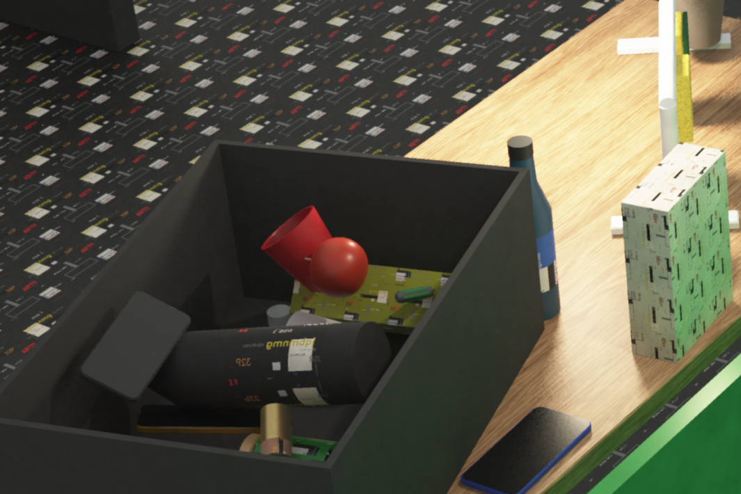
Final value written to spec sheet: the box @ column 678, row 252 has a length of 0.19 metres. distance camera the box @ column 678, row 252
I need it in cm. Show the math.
True size ≈ 19.0 cm (given)
Endpoints: (671, 150), (682, 358)
Size in pixels = √((682 − 671)² + (358 − 150)²) = 208 px
Focal length ≈ 2600 px
Distance = focal length × true size / size in pixels = 2600 × 19.0 / 208 = 237.5 cm
